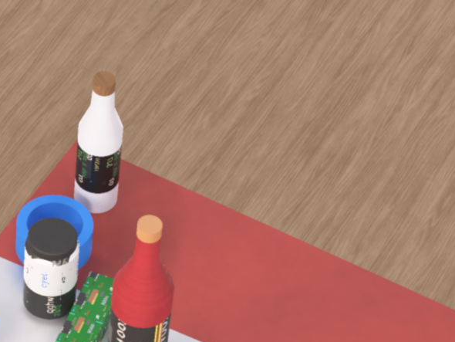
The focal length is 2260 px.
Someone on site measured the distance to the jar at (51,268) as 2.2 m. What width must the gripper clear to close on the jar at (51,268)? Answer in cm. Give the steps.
Depth ≈ 220.0 cm (your figure)
Edges: (24, 267), (77, 269)
Size in pixels = sqrt((77 - 24)^2 + (269 - 267)^2) = 53 px
Actual size = depth * size in pixels / focal length = 220.0 * 53 / 2260 = 5.2 cm
